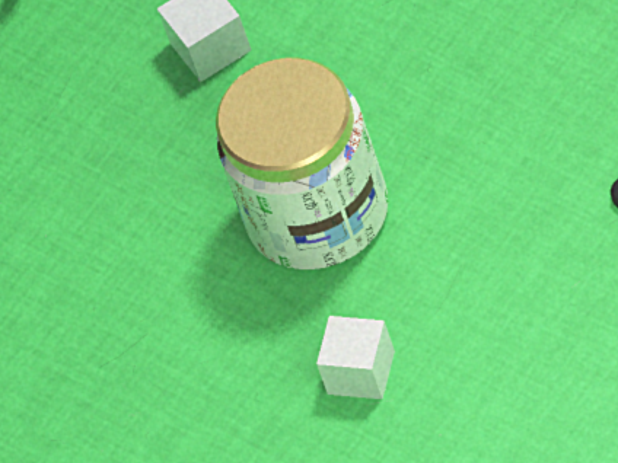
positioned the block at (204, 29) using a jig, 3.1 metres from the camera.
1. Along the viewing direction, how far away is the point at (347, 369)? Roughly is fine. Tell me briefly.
That's 3 metres.
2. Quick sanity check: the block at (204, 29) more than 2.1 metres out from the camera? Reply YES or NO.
YES
